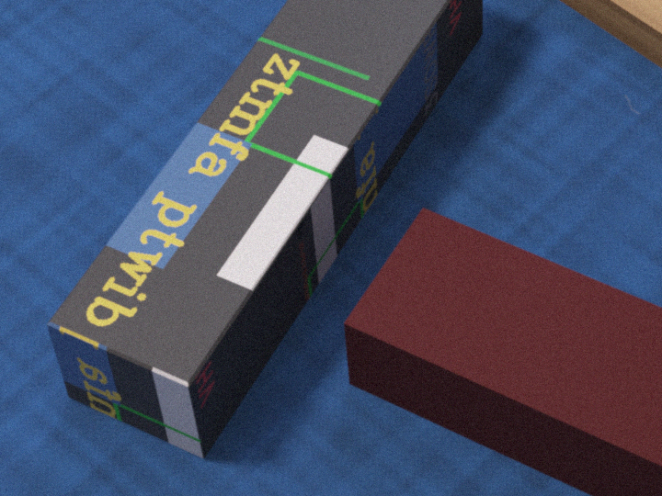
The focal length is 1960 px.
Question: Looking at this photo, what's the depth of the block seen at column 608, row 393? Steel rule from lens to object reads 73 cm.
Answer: 73 cm.

